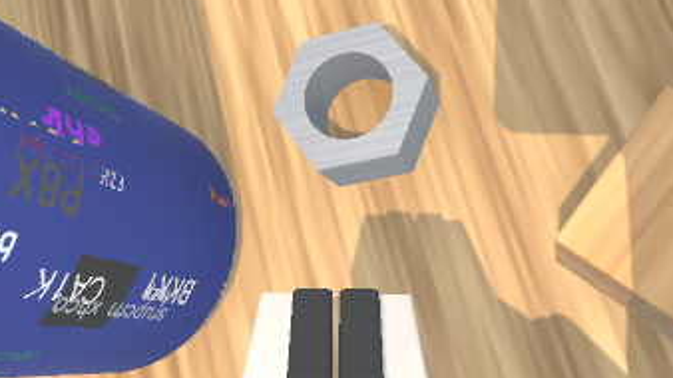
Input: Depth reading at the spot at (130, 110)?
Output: 14.3 centimetres
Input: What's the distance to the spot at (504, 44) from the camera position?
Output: 16.8 centimetres
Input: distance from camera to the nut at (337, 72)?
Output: 17 centimetres
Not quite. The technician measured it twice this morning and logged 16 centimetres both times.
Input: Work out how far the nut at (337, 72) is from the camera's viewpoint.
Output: 16 centimetres
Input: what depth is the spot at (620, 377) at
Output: 13.7 centimetres
